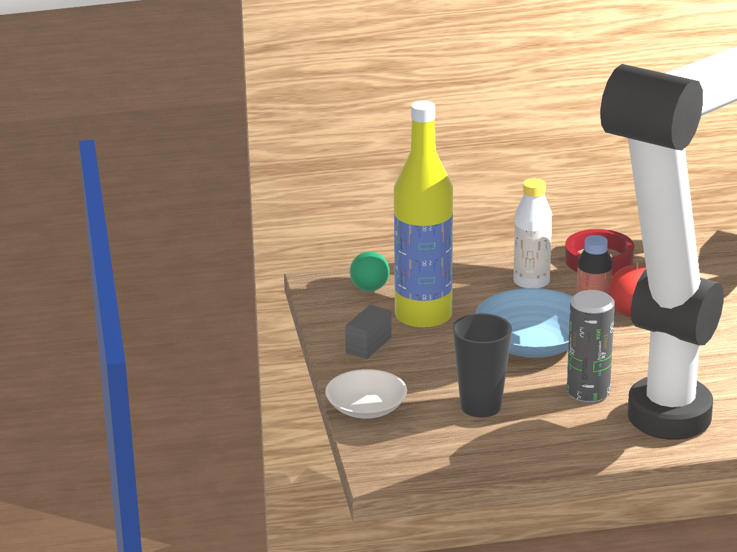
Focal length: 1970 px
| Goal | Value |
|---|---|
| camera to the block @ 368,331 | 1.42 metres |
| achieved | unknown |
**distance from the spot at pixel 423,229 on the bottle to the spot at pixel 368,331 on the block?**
0.15 metres

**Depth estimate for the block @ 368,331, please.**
2.49 metres

